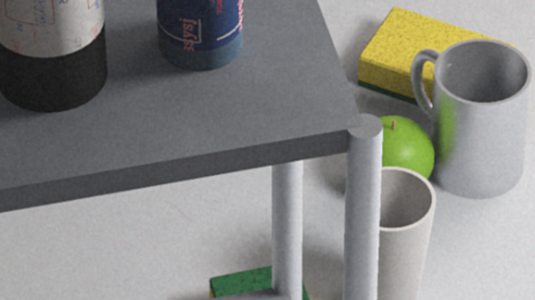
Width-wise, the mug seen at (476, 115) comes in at 0.08 meters.
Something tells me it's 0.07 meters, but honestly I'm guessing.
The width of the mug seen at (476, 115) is 0.08 meters.
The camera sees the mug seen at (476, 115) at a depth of 2.3 meters.
